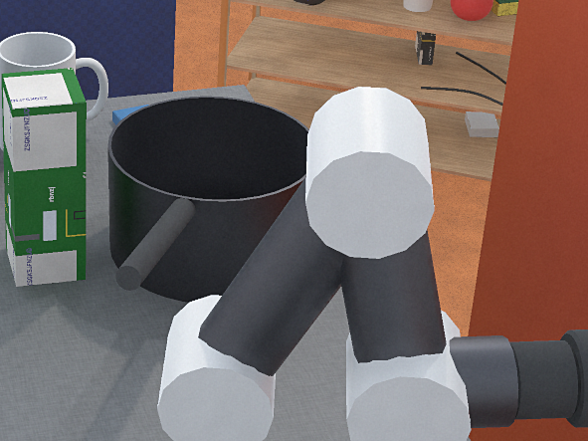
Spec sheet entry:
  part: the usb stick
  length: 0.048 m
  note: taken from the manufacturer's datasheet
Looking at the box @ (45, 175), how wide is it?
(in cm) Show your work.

Depth ≈ 150.2 cm
Edge pixels: (4, 178), (85, 176)
Apparent span = √((85 − 4)² + (178 − 176)²) = 81 px
Focal length ≈ 1640 px
Actual span = depth × apparent span ÷ focal length = 150.2 × 81 ÷ 1640 = 7.4 cm
